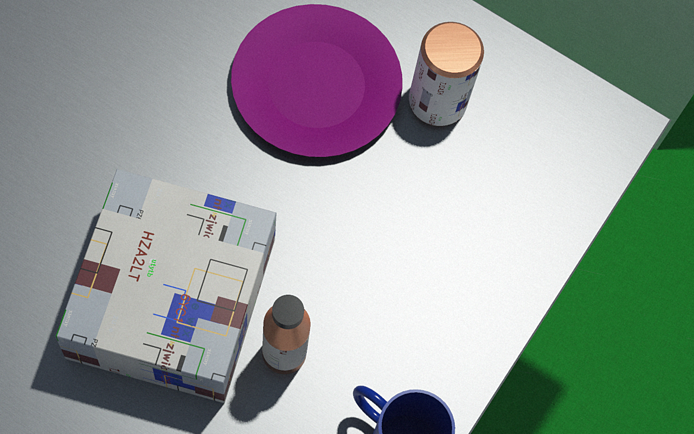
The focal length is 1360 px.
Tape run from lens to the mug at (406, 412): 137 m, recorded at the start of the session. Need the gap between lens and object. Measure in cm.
It looks closer to 137 cm, so I'd double-check that 137 m.

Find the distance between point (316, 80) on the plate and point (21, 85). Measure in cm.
around 32 cm

